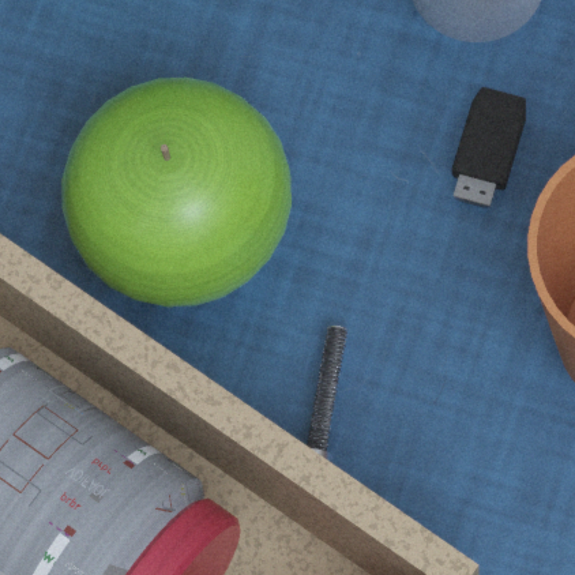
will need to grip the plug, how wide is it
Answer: 2 cm
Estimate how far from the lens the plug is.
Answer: 115.6 cm
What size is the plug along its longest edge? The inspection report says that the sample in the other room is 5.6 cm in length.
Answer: 4.3 cm
